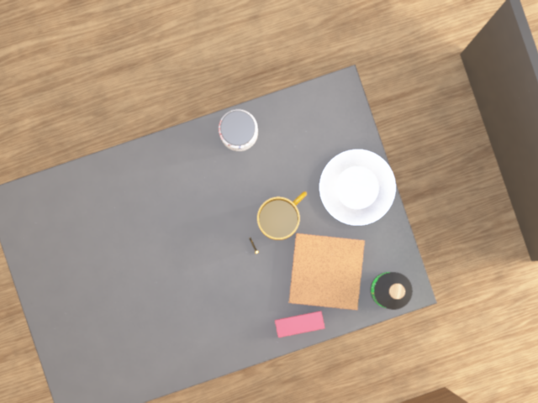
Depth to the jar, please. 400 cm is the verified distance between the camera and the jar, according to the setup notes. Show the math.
Depth = 400.0 cm (your figure)
There's nothing to calculate: the depth is 400.0 cm.
